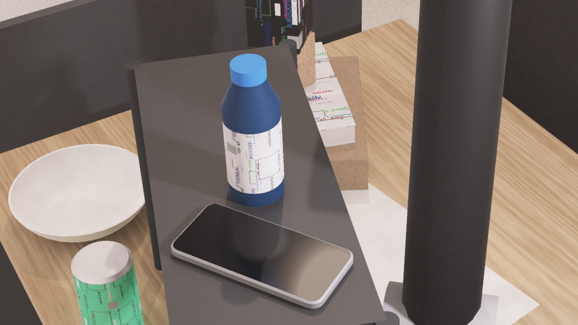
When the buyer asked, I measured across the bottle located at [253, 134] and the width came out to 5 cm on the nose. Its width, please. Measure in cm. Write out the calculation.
True size = 5.0 cm (from the question)
There's nothing to calculate: the width is 5.0 cm.
